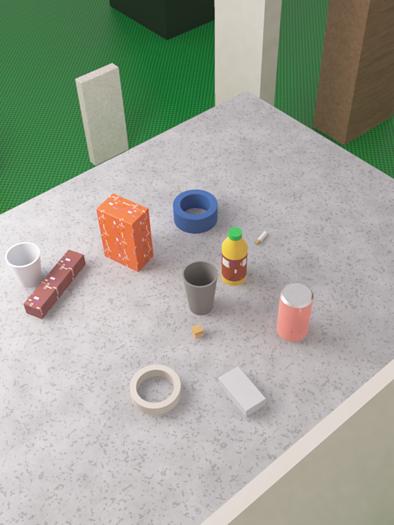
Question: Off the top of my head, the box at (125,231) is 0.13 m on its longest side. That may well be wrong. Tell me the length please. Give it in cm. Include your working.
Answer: Depth ≈ 148.5 cm
Edges: (121, 197), (128, 267)
Size in pixels = √((128 − 121)² + (267 − 197)²) = 70 px
Focal length ≈ 650 px
Actual size = depth × size in pixels ÷ focal length = 148.5 × 70 ÷ 650 = 16.0 cm
